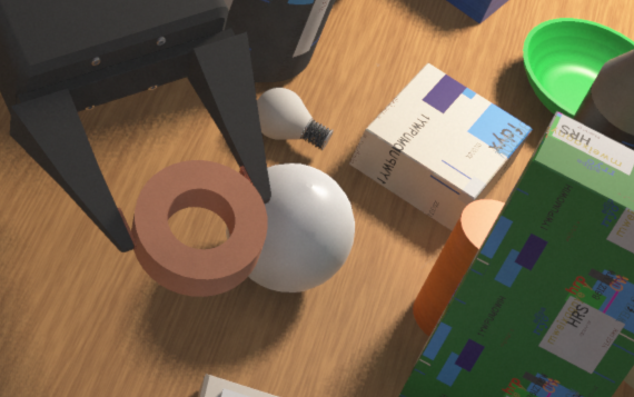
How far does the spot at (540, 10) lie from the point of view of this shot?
47.7 in
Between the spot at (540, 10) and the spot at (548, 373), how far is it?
14.6 in
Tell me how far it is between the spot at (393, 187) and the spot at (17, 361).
10.2 in
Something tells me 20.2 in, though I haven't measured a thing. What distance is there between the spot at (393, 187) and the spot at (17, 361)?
10.2 in
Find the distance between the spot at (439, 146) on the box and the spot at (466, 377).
6.7 in
